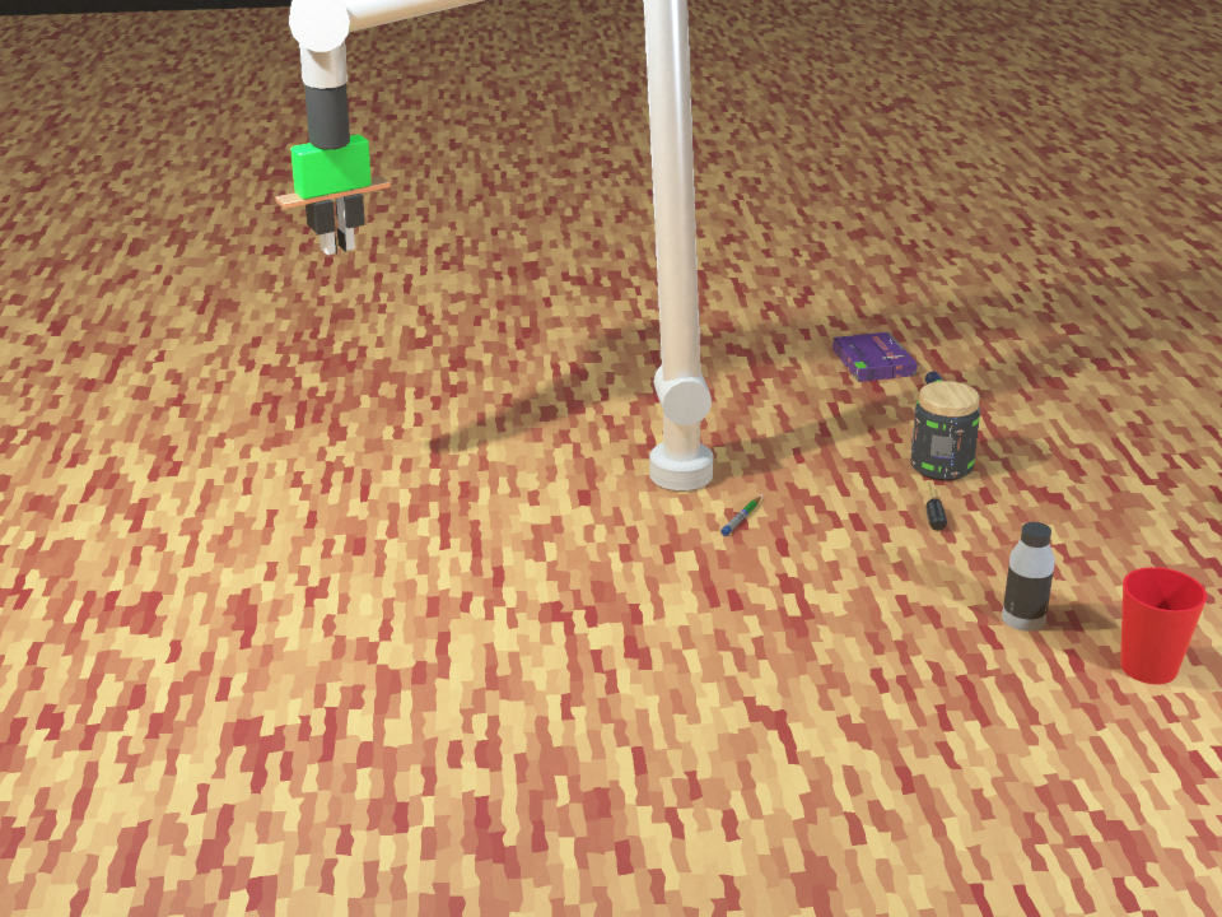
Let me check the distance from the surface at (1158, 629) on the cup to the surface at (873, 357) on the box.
2.5 feet
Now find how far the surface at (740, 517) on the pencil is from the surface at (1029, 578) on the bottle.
1.2 feet
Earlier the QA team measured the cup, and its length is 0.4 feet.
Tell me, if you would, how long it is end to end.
0.4 feet
